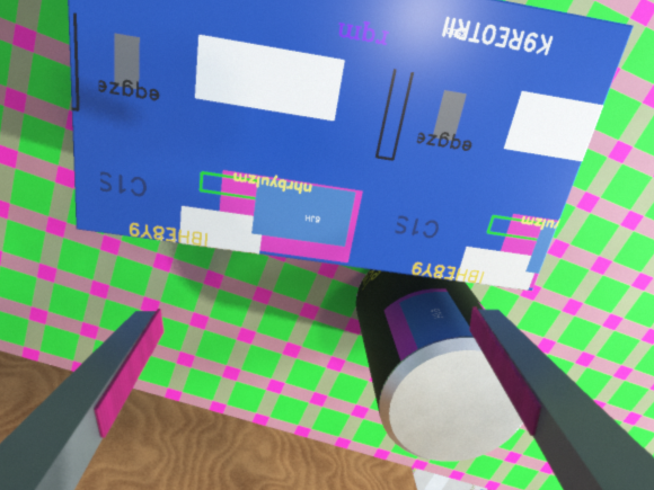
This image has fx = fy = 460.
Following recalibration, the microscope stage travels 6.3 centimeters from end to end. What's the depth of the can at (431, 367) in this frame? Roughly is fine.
approx. 21 centimeters

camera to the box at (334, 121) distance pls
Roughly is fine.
approx. 18 centimeters

